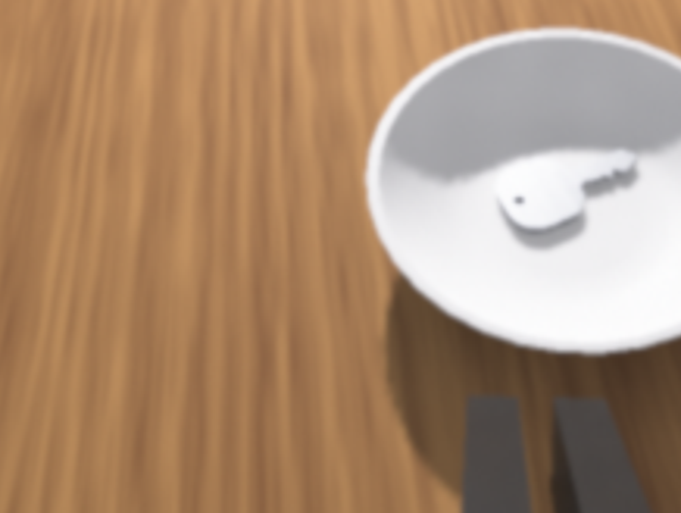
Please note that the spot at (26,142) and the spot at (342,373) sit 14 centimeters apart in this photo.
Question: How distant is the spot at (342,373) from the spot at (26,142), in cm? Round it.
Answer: 14 centimeters

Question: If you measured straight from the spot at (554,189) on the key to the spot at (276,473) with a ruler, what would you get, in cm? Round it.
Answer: 11 centimeters

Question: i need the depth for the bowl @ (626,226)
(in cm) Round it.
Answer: 25 centimeters

